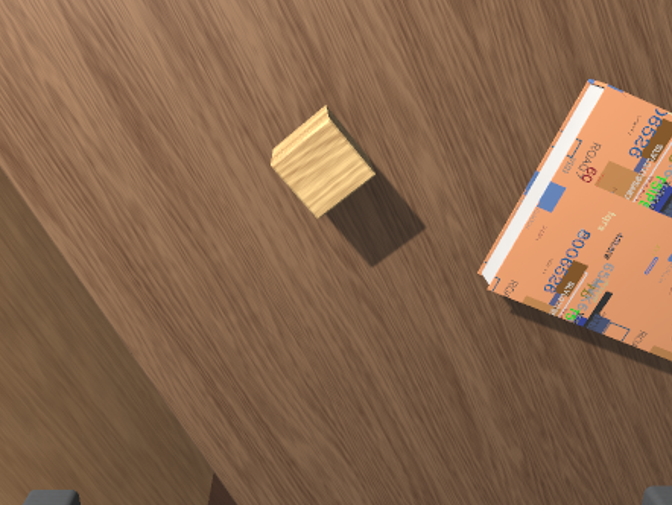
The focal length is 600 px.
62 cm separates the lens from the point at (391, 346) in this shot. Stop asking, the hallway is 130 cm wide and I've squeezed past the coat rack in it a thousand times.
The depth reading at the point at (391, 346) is 62 cm.
